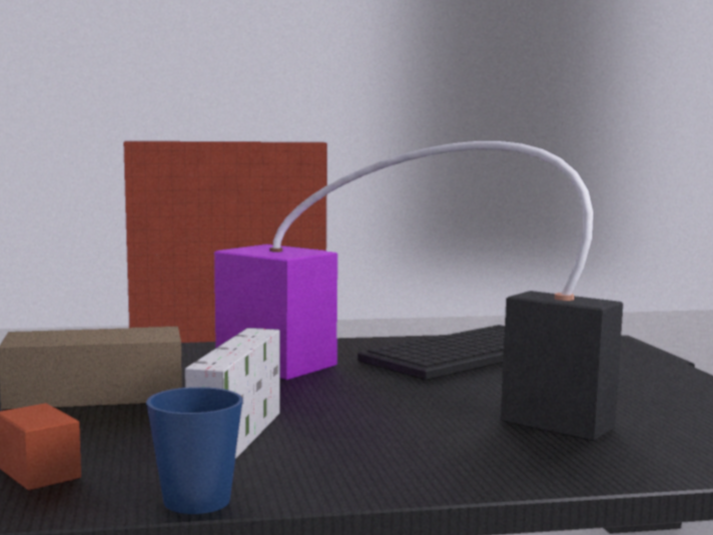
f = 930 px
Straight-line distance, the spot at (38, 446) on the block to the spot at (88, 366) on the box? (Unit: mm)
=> 253 millimetres
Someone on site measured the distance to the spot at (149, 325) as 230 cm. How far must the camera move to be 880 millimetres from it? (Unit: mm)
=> 1420 millimetres
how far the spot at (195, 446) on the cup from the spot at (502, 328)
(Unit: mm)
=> 778 millimetres
